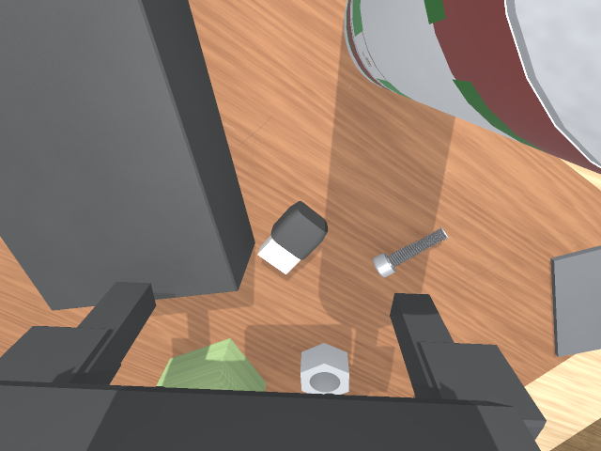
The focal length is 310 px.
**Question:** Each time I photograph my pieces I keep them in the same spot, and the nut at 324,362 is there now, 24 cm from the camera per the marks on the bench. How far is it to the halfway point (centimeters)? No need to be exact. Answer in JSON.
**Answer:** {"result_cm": 12}

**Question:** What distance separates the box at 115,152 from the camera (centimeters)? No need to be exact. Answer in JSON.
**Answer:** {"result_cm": 14}

